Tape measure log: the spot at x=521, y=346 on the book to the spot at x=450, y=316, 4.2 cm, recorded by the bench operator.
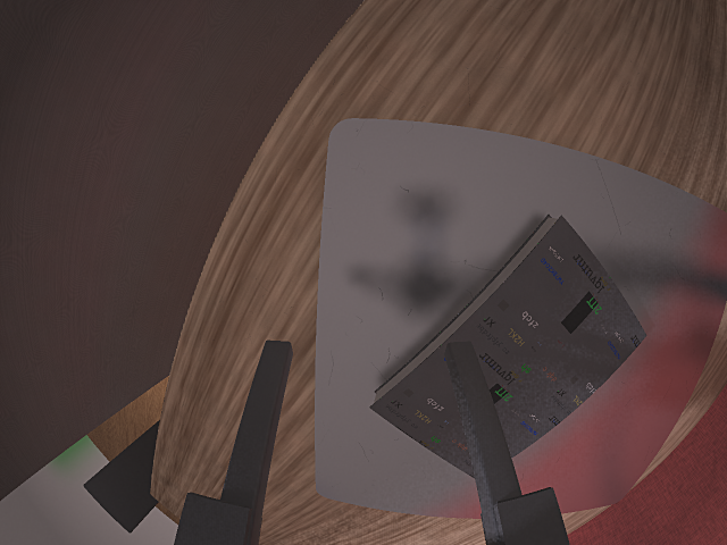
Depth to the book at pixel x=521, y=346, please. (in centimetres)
~13.1 cm
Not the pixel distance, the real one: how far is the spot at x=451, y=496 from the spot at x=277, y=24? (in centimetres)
~52.3 cm
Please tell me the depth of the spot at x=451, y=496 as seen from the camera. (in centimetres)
~18.3 cm
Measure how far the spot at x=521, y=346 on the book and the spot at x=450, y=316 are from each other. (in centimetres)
4.2 cm
